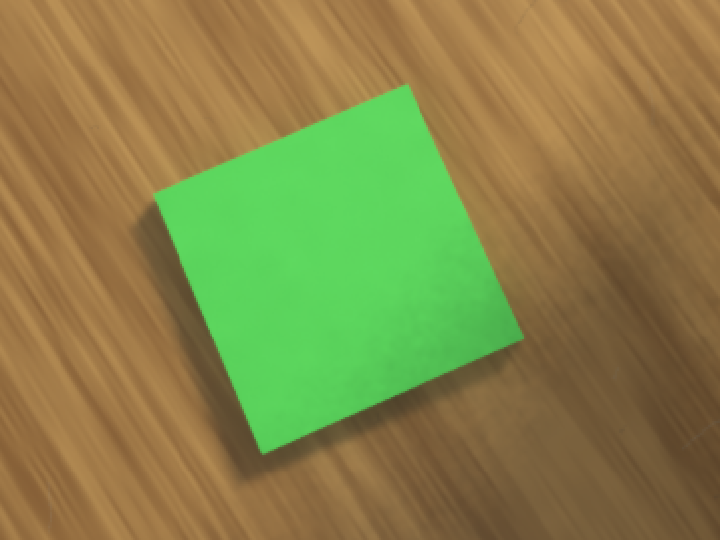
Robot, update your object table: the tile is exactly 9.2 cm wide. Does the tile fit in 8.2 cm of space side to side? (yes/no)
no
